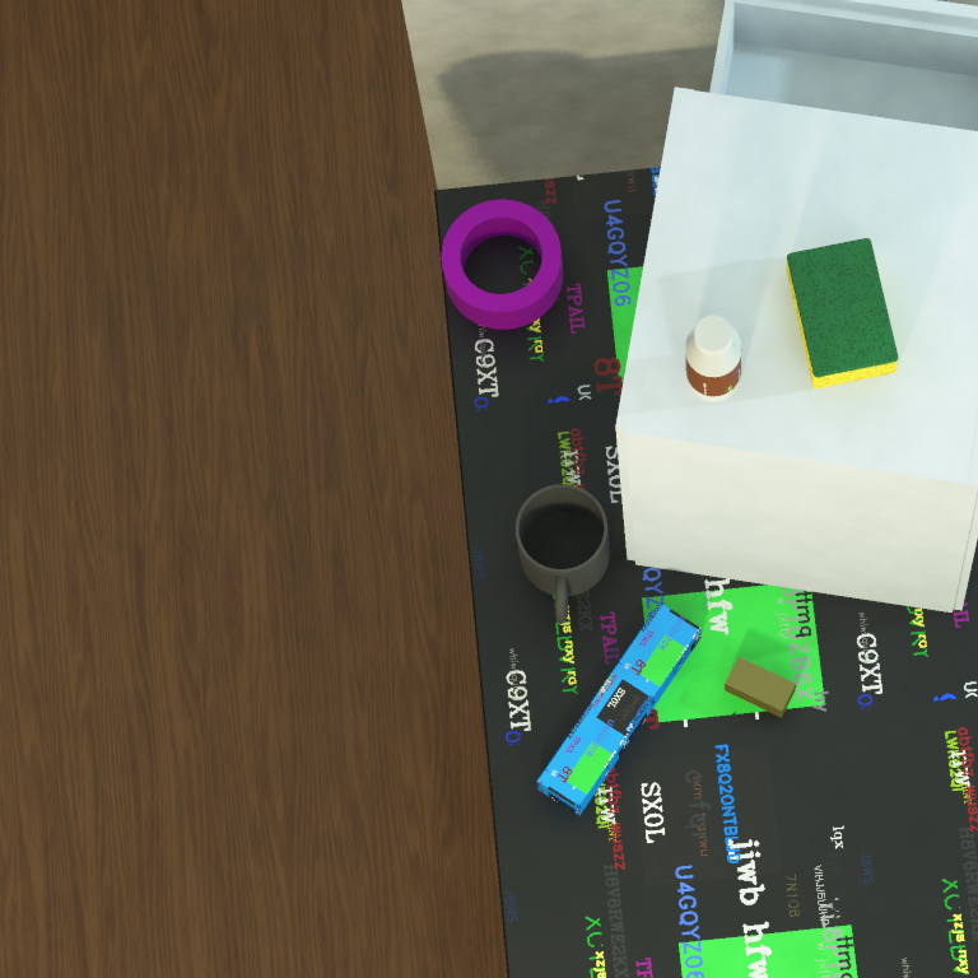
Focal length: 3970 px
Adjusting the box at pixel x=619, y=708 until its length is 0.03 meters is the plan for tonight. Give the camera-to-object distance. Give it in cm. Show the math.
Real size: about 20.2 cm
Endpoints: (556, 800), (682, 616)
Size in pixels = sqrt((682 - 556)^2 + (800 - 616)^2) = 223 px
Depth = focal length * real size / size in pixels = 3970 * 20.2 / 223 = 359.6 cm
